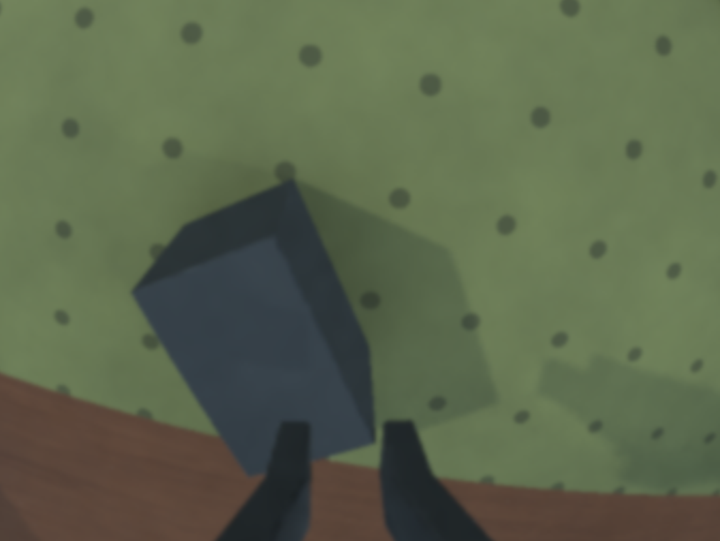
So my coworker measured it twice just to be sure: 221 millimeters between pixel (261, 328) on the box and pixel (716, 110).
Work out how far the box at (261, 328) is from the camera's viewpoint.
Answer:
169 millimeters
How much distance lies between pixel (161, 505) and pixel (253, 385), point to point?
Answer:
1303 millimeters
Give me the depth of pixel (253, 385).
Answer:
178 millimeters
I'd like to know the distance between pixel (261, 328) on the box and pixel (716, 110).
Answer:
221 millimeters
